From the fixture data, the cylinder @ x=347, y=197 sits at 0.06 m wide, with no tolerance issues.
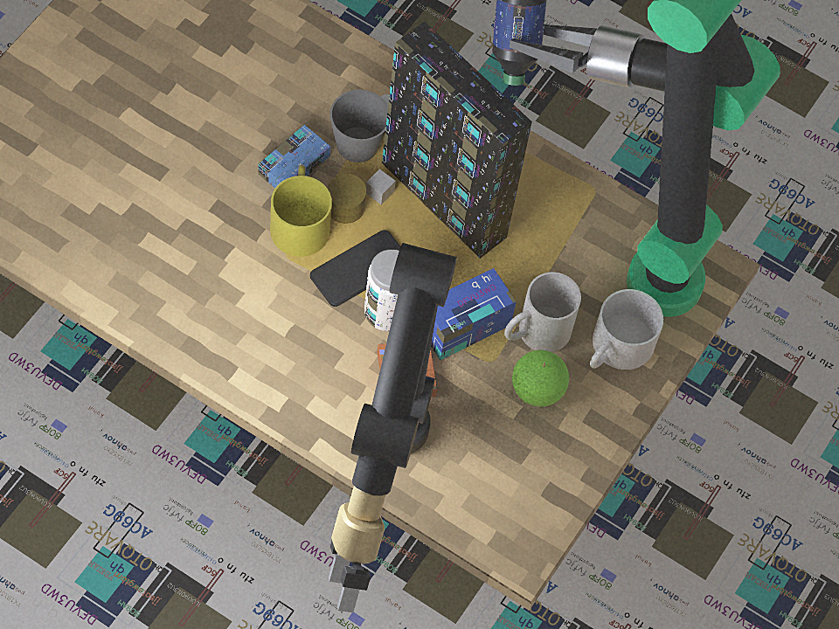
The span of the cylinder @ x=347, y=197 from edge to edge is 0.06 m.
